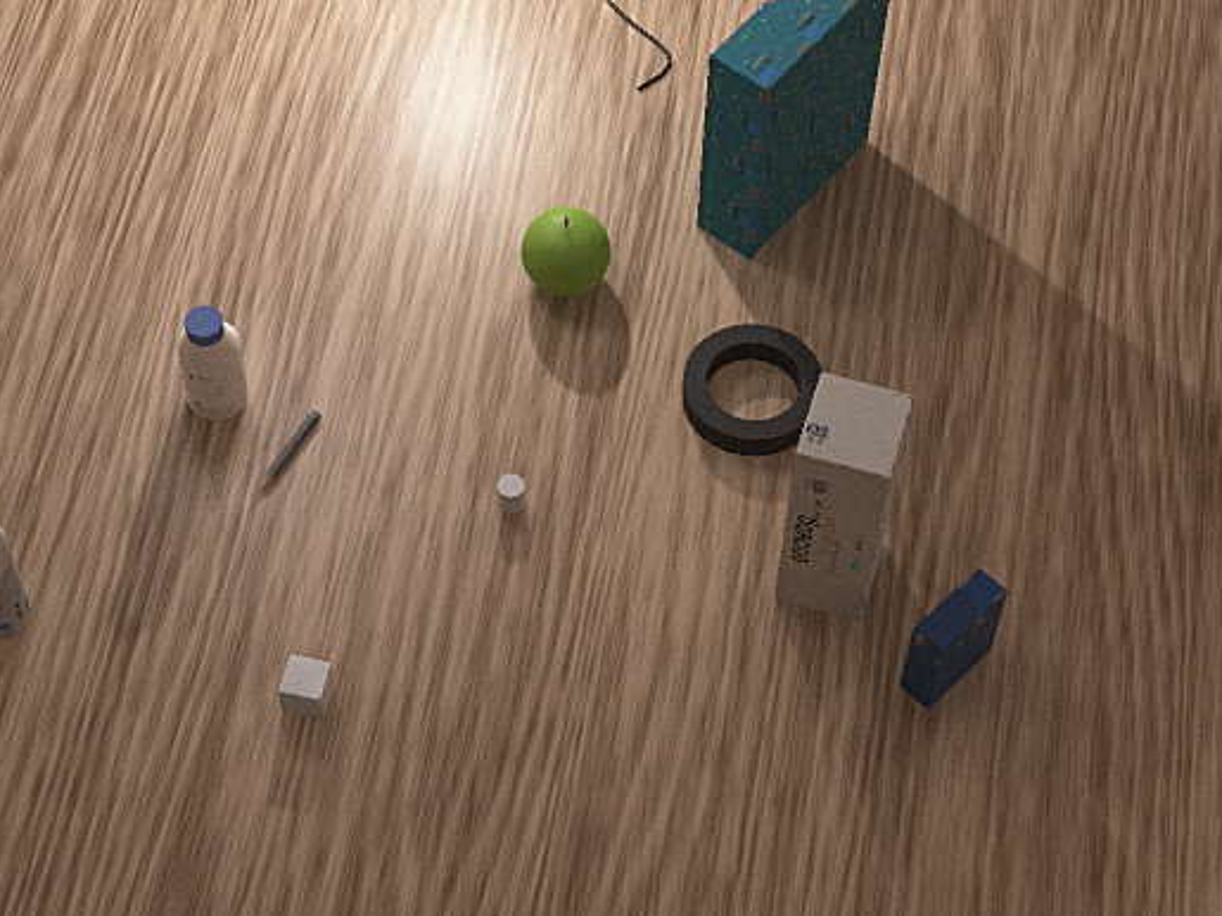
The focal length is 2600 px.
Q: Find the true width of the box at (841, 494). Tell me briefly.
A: Maybe 0.07 m.
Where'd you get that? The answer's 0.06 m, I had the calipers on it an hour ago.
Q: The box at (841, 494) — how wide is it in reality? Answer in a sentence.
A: The stated value is 0.06 m.
